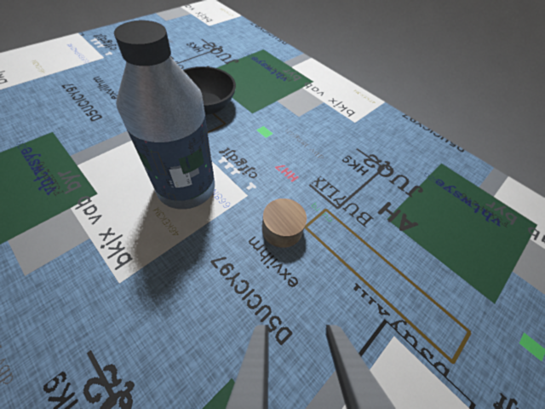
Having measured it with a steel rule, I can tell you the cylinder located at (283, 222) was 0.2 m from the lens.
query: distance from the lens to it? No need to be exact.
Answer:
0.2 m
